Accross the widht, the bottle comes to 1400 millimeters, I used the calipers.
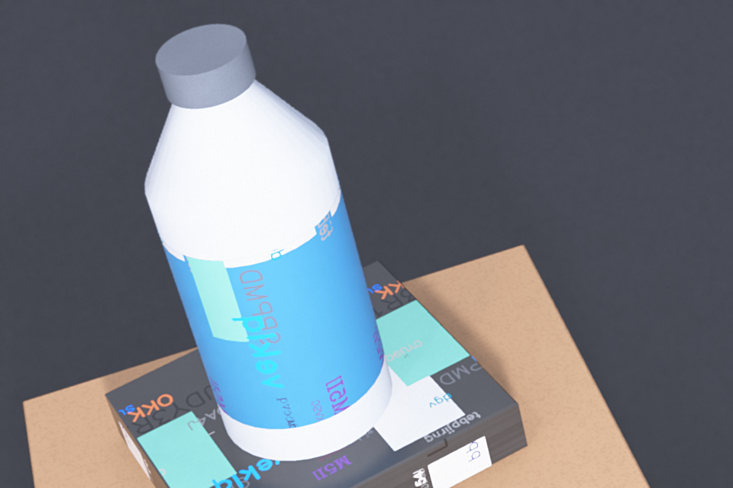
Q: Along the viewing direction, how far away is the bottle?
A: 663 millimeters
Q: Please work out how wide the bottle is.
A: About 62 millimeters, going by the photo. Is 1400 millimeters a typo?
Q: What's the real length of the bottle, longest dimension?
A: 159 millimeters
